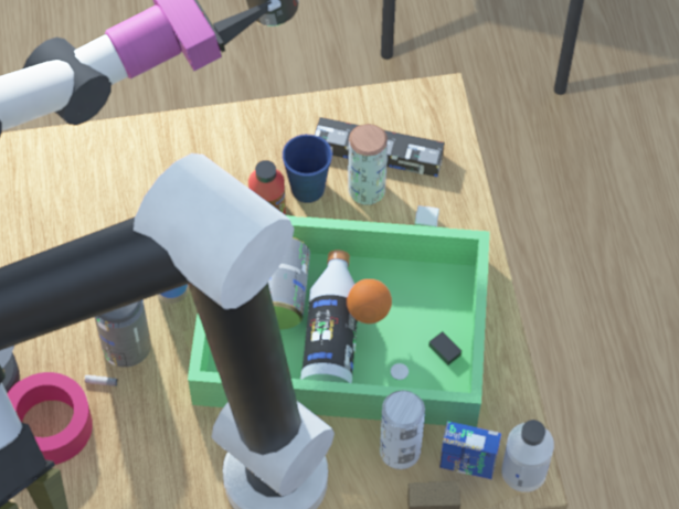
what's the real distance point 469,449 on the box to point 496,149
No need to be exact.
The straight-line distance between point 469,449 on the box and point 496,149 is 1.5 m.
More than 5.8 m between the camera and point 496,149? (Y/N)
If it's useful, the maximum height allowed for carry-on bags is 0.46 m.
N.
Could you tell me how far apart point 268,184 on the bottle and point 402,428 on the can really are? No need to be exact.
Measured point to point, point 268,184 on the bottle and point 402,428 on the can are 0.4 m apart.
